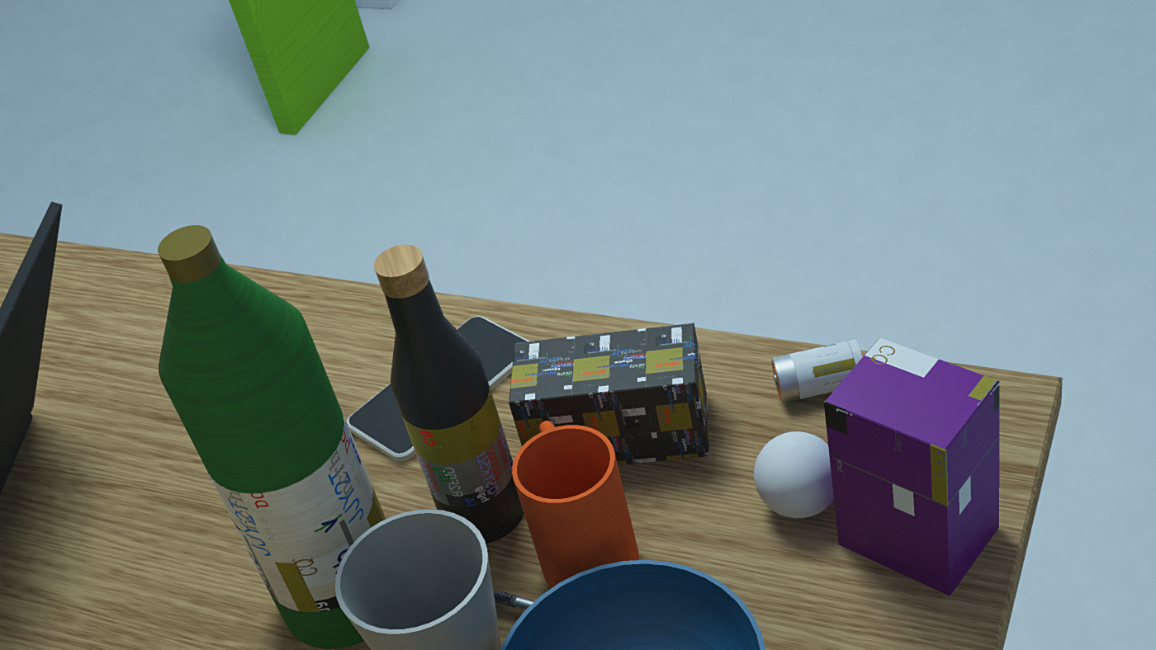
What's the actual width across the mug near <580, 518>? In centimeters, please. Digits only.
6.4
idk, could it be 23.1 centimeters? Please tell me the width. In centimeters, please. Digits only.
6.4
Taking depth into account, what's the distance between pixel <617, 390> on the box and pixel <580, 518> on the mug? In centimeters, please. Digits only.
11.7
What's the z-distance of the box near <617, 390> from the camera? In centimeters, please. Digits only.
101.4
